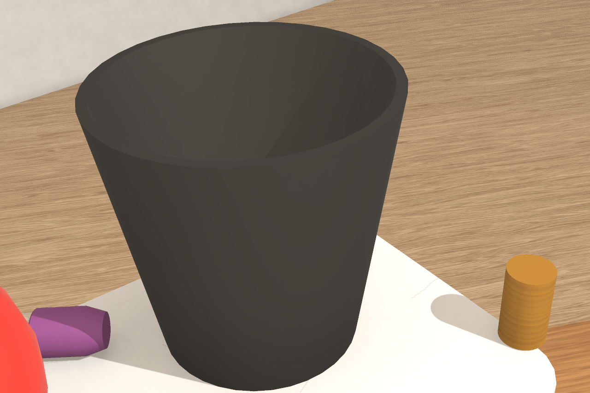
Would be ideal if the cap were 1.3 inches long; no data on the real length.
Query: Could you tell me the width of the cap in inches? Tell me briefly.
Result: Approximately 0.5 inches.
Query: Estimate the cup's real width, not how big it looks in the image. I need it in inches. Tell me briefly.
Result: Something like 3 inches.
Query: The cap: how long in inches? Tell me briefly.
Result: Approximately 1.1 inches.
